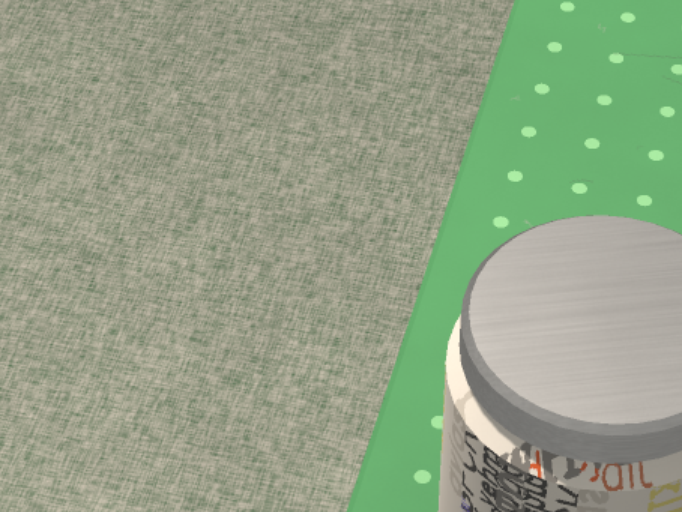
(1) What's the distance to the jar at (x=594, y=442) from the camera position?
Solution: 615 mm
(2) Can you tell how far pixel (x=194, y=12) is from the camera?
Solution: 2178 mm
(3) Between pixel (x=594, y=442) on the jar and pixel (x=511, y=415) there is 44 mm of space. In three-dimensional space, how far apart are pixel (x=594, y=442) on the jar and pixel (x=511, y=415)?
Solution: 44 mm
